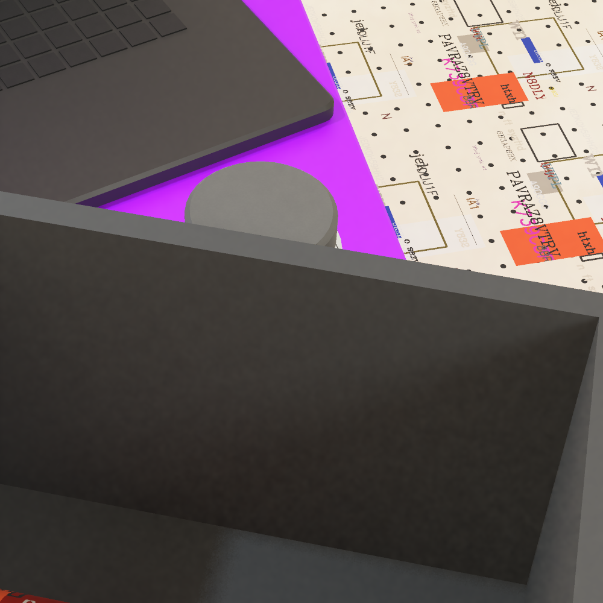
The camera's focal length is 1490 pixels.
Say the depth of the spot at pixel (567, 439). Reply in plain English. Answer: The scene depth at the spot at pixel (567, 439) is 21.4in.
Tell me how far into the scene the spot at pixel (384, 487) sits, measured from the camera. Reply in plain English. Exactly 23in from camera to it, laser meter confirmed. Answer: The range from the camera to the spot at pixel (384, 487) is 23in.
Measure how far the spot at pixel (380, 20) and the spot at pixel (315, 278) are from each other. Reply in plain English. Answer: Measured in 3D, the distance from the spot at pixel (380, 20) to the spot at pixel (315, 278) is 56.2in.
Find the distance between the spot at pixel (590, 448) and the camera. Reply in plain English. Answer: The depth of the spot at pixel (590, 448) is 17.9in.
